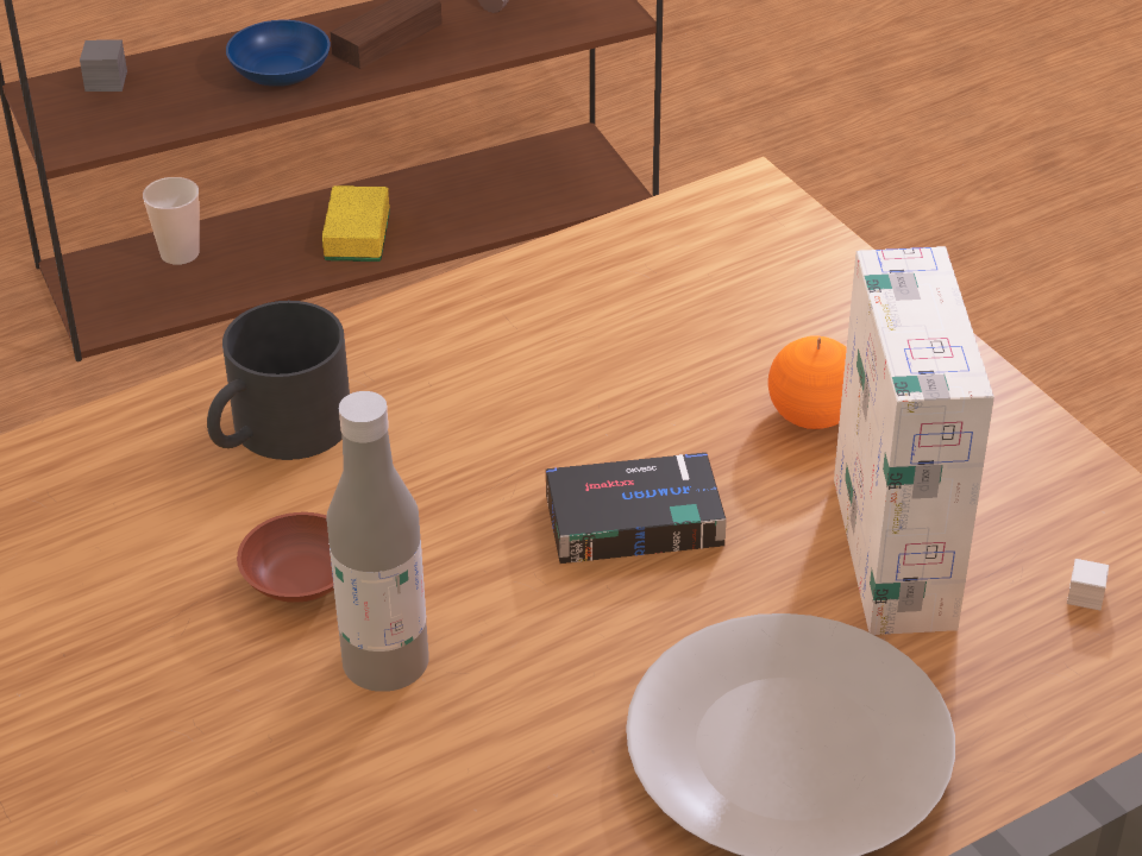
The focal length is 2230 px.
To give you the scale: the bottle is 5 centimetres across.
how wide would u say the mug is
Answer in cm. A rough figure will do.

8 centimetres

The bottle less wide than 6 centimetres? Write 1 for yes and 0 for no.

1

